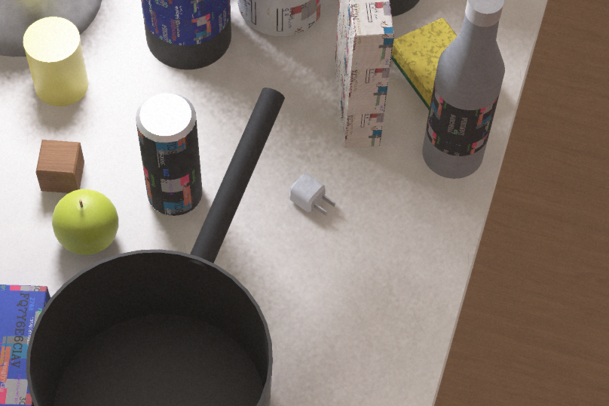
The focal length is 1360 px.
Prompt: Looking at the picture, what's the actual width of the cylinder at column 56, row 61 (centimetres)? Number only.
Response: 5.3

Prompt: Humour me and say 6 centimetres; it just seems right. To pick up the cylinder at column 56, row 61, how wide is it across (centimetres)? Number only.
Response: 5.3

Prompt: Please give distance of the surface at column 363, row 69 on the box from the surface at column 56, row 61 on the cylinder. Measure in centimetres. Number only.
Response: 29.7

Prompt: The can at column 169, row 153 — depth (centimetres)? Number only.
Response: 119.5

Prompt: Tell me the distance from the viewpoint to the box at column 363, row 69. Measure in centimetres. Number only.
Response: 122

